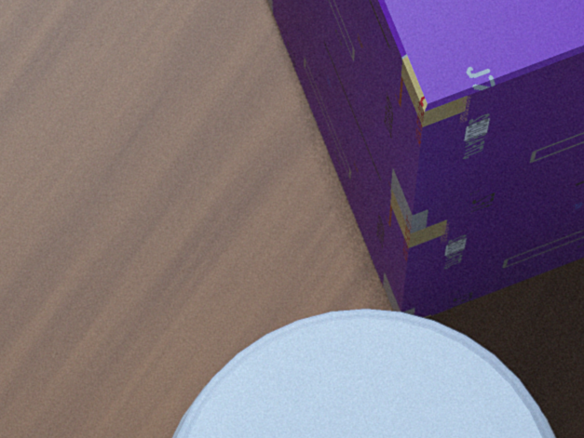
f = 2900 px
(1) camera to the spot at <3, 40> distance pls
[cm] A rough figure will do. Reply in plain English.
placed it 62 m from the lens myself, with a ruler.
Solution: 62 m can't be right. It looks like about 62 cm.
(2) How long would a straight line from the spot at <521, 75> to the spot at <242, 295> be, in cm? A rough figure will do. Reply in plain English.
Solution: 17 cm or so.
